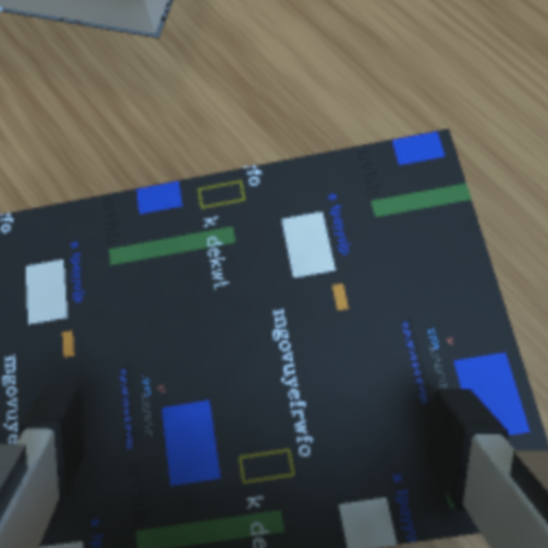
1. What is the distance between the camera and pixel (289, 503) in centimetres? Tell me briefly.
Somewhere near 16.8 centimetres.
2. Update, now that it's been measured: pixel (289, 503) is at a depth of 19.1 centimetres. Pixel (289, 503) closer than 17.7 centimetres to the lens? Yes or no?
no
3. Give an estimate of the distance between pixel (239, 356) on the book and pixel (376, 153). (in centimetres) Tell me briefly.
Straight line: 9.3 centimetres.
